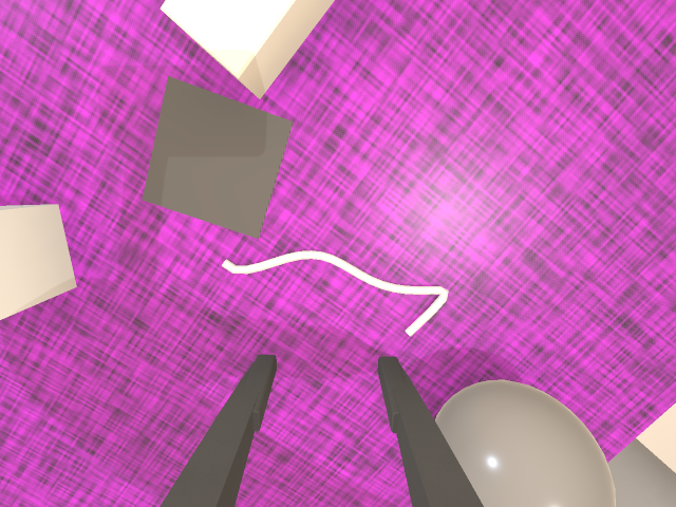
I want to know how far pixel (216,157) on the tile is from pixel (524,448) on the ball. 6.3 inches
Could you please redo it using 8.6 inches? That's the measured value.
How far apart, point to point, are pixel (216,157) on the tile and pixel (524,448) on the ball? 8.6 inches
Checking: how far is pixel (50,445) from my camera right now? 9.5 inches
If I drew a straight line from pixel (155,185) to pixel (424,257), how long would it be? 6.6 inches
